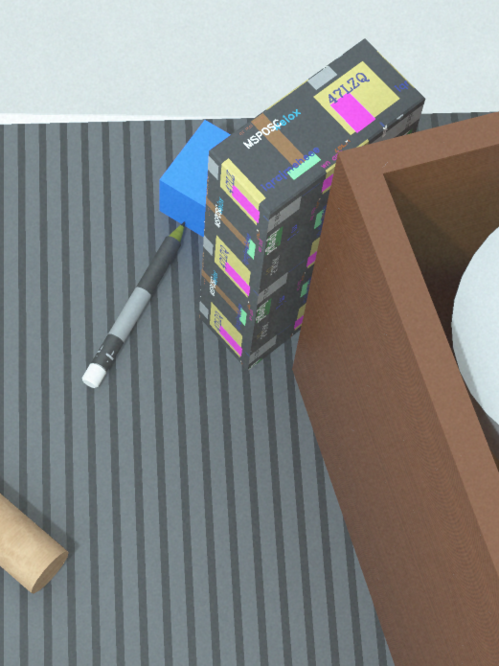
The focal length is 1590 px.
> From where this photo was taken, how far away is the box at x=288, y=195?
Roughly 24.8 inches.
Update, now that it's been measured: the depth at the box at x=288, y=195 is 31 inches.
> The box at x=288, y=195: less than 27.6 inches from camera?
No.
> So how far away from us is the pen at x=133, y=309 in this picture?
Roughly 38.6 inches.
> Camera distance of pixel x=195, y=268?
Roughly 39.6 inches.
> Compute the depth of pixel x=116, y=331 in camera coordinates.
Roughly 38.4 inches.
